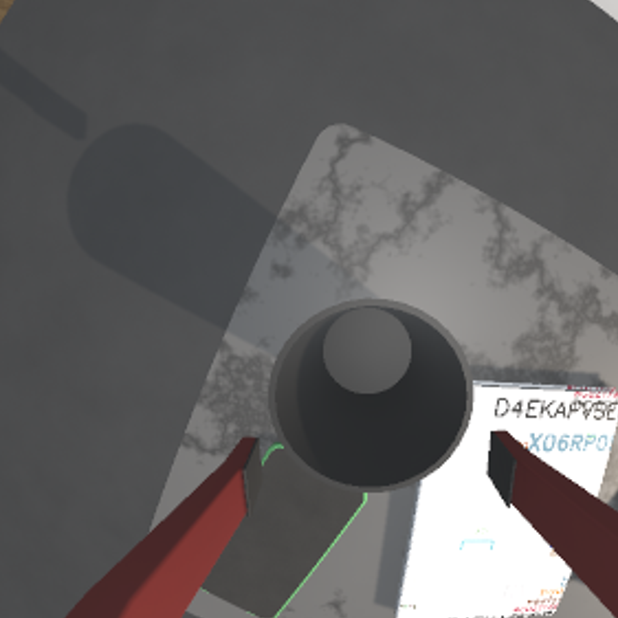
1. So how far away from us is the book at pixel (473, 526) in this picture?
28 cm
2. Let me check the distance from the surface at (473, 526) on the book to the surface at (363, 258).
19.8 cm
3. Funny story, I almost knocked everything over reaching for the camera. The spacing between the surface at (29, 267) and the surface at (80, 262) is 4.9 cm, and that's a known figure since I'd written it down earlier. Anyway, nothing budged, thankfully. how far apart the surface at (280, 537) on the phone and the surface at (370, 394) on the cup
12.6 cm
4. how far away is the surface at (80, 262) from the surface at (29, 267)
4.9 cm
